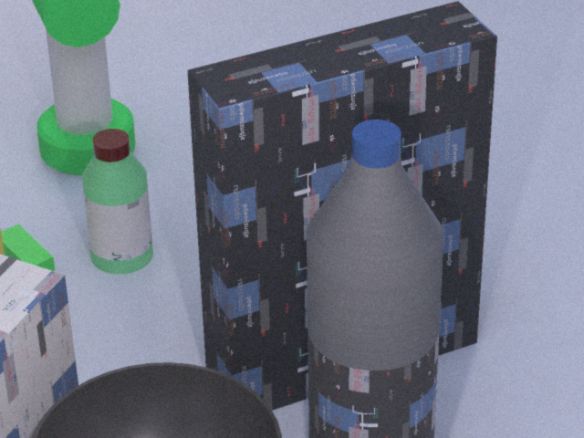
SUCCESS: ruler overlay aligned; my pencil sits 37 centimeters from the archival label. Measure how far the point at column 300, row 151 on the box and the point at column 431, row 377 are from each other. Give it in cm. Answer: The vector from the point at column 300, row 151 on the box to the point at column 431, row 377 has a length of 17.8 centimeters.
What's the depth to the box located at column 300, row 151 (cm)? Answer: The z-distance from the camera to the box located at column 300, row 151 is 115.8 centimeters.
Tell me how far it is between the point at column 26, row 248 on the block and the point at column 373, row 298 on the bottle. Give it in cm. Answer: The Euclidean distance from the point at column 26, row 248 on the block to the point at column 373, row 298 on the bottle measures 46.7 centimeters.
